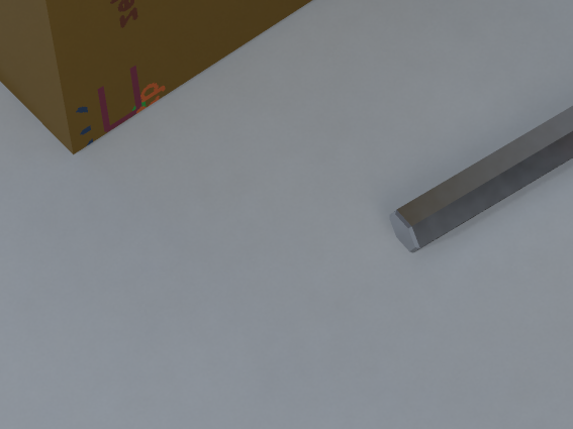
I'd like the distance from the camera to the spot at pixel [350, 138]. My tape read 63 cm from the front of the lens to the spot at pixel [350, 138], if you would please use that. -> 63 cm
